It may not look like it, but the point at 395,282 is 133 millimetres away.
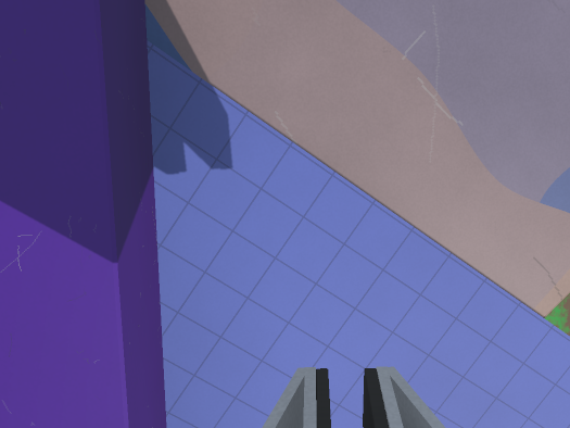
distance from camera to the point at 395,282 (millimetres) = 133
